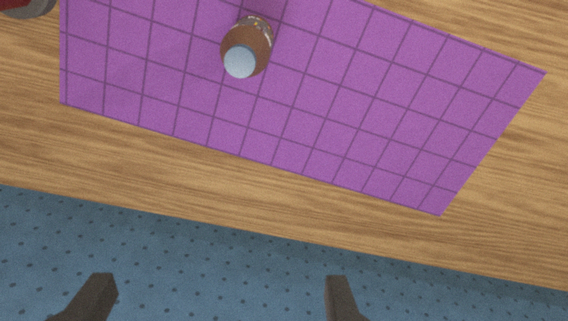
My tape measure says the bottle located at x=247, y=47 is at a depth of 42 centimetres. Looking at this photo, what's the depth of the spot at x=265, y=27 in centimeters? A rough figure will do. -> 50 centimetres.
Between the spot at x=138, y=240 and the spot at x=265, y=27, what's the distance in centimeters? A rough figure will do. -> It comes to 75 centimetres.
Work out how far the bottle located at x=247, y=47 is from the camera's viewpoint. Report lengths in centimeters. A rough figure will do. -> I'll go with the given 42 centimetres.
